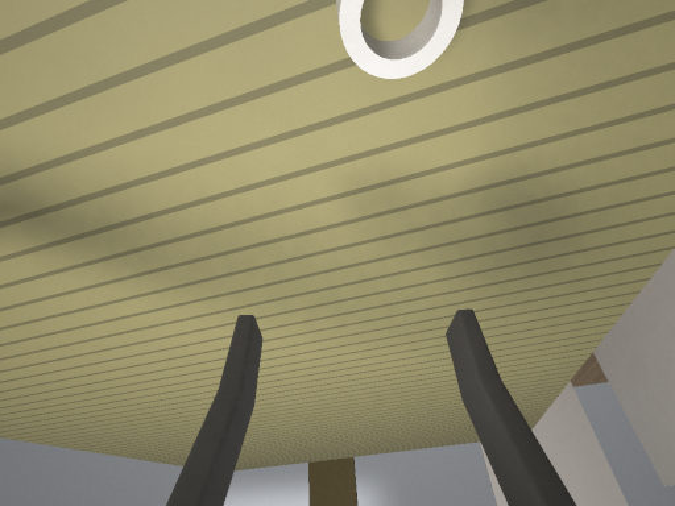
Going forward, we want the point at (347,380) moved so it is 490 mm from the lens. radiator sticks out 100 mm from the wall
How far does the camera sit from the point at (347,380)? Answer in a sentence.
Along the camera's viewing axis, the point at (347,380) is 543 mm out.
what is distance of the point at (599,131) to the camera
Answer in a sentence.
The distance from the camera to the point at (599,131) is 207 mm.
